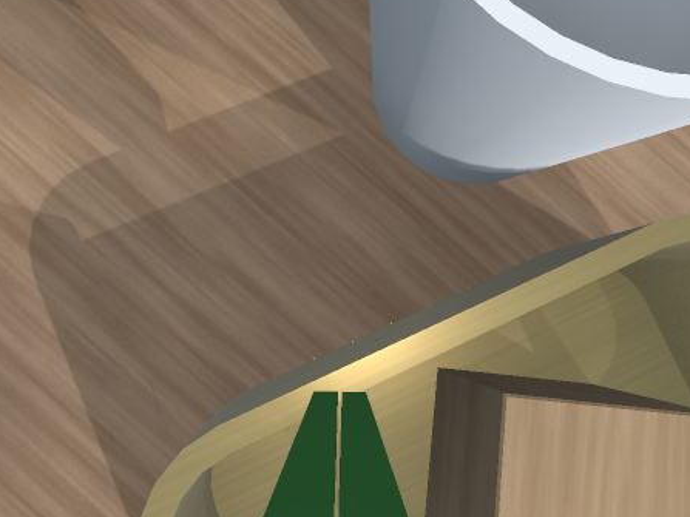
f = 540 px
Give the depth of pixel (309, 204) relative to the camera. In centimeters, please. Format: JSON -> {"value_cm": 15}
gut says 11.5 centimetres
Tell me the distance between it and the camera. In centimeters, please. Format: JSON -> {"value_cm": 15}
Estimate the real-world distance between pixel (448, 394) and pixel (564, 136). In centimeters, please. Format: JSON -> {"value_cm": 7}
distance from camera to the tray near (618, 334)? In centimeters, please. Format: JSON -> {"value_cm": 14.9}
